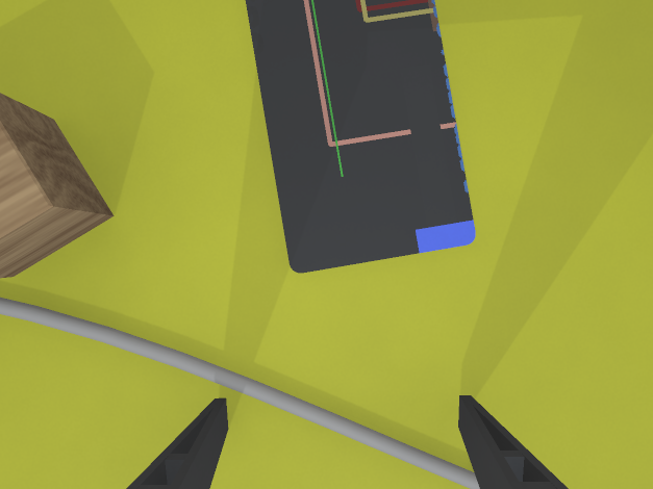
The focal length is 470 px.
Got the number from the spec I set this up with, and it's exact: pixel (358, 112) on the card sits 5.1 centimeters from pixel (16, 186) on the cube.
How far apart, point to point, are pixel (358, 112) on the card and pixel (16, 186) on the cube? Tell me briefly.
It's 5.1 centimeters, as stated.

